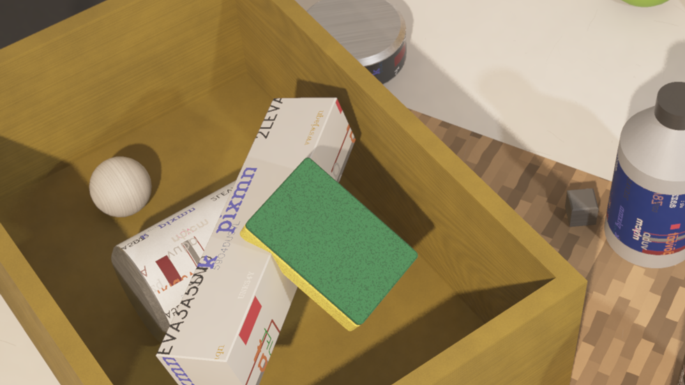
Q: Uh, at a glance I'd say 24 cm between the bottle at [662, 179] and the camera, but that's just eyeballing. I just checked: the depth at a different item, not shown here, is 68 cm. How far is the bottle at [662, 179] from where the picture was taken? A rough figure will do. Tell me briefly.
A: About 77 cm from the camera.
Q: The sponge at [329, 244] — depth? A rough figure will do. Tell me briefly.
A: That's 71 cm.
